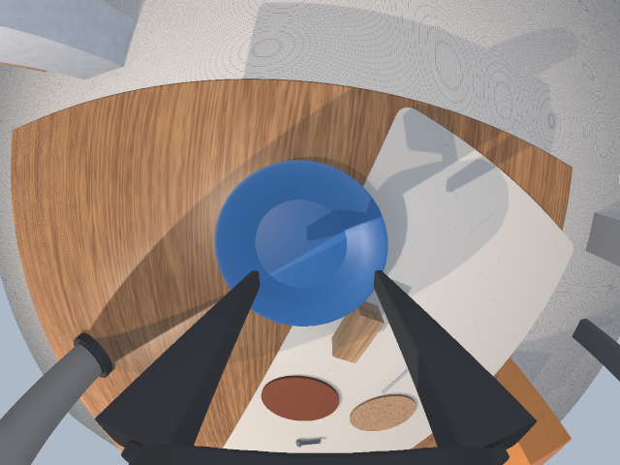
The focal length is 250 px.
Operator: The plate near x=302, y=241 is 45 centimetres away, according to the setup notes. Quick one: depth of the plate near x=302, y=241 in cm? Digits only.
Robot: 45
